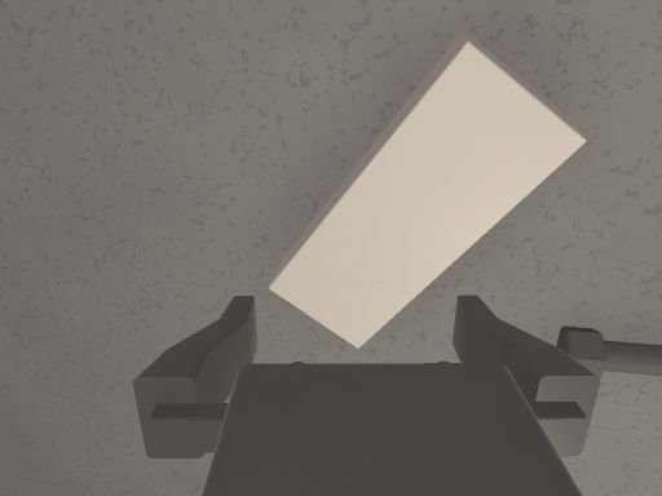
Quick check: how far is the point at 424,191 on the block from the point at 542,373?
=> 3.6 inches.
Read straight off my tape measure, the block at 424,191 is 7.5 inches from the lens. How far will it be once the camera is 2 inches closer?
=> 5.5 inches.
